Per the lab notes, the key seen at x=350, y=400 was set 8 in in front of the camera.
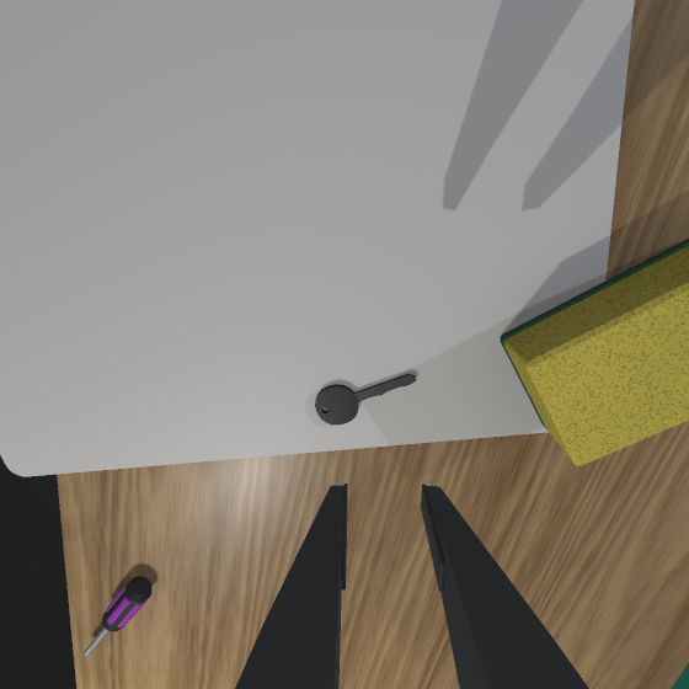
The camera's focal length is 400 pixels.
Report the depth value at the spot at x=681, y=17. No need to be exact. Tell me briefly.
6 in.
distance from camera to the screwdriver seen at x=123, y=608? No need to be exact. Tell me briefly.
10 in from the camera.
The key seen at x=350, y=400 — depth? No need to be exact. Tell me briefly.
8 in.
